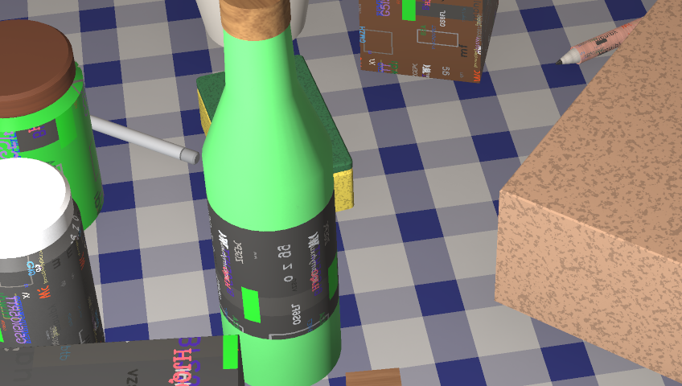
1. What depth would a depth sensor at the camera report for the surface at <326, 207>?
78.2 cm.
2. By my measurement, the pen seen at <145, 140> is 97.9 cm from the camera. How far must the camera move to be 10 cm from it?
87.9 cm.
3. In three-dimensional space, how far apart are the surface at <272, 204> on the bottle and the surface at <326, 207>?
3.4 cm.
